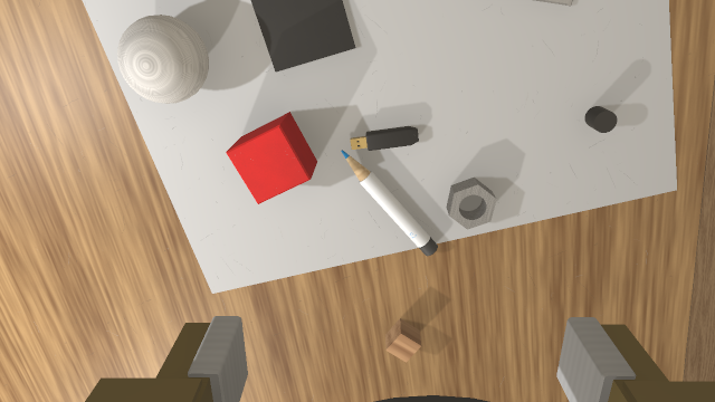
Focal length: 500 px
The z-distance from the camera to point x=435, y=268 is 41.4 cm.
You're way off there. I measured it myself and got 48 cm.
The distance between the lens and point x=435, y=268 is 48 cm.
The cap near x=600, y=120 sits 40 cm from the camera.
